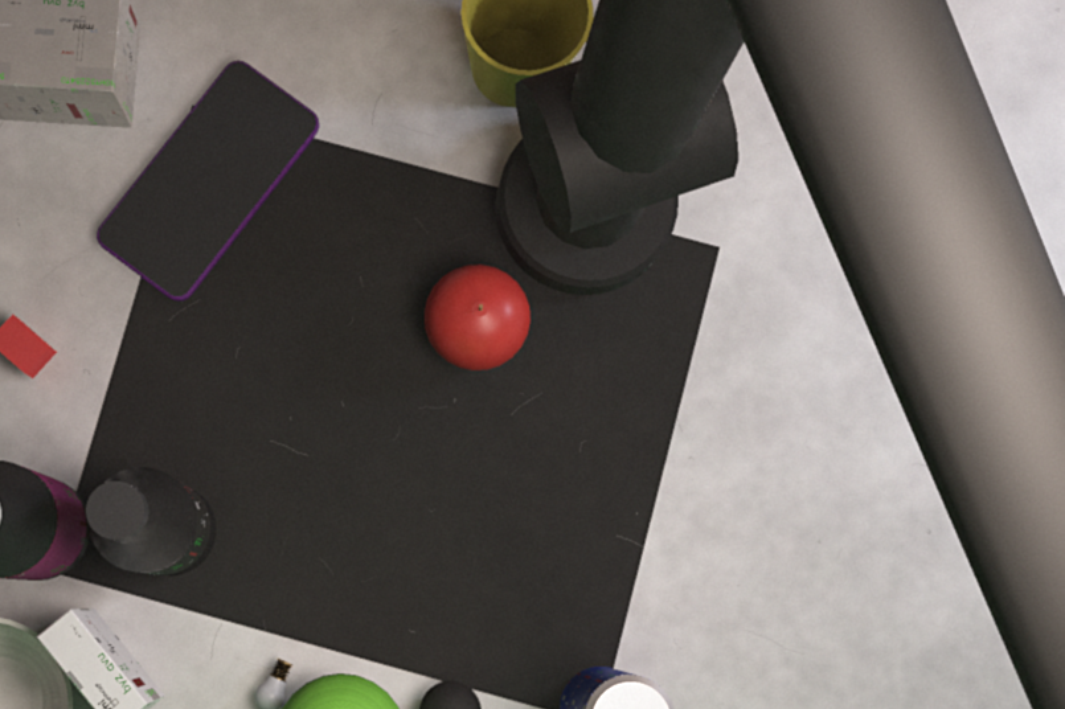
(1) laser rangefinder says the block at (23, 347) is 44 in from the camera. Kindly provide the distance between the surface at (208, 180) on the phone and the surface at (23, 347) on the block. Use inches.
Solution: 6.8
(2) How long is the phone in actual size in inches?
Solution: 6.5
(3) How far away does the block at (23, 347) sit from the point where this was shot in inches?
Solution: 44
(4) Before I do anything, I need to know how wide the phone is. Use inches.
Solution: 3.1
